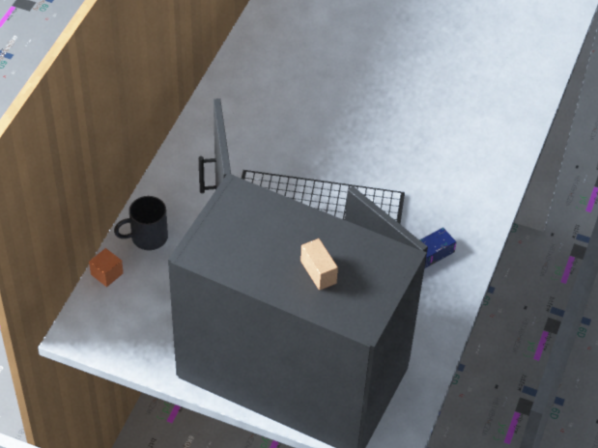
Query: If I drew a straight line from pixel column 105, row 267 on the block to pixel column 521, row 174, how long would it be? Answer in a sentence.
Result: The straight-line distance between pixel column 105, row 267 on the block and pixel column 521, row 174 is 3.1ft.
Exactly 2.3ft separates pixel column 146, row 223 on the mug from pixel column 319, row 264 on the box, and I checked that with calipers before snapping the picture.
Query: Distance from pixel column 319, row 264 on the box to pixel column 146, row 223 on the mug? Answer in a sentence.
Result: As the crow flies, pixel column 146, row 223 on the mug to pixel column 319, row 264 on the box is 2.3ft.
